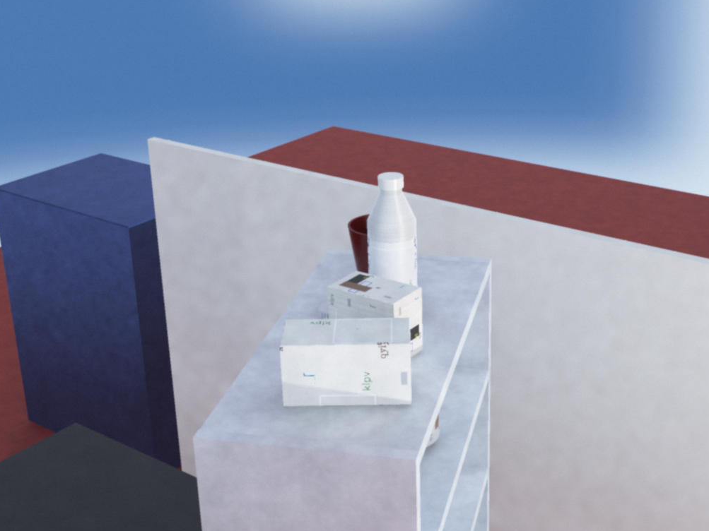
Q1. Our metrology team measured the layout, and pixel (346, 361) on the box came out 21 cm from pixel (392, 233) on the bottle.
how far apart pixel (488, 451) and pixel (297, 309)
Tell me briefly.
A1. It comes to 41 cm.

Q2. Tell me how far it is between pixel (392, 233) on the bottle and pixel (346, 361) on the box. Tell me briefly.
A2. I get 21 cm.

